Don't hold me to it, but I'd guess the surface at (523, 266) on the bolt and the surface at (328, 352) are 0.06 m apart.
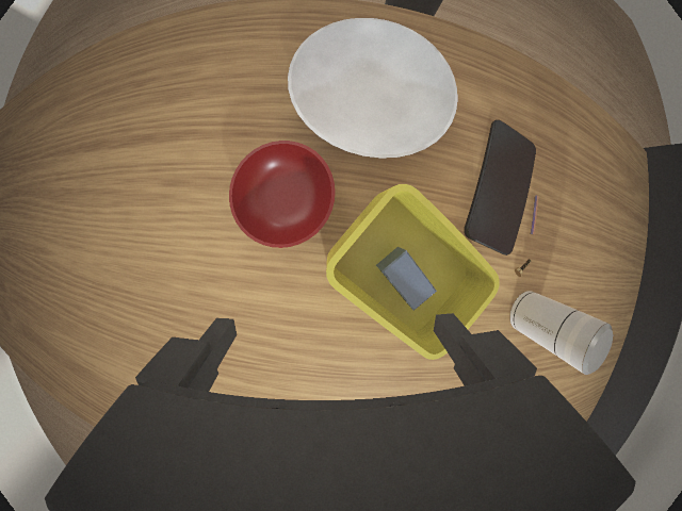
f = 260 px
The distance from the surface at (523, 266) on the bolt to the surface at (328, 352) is 0.25 m.
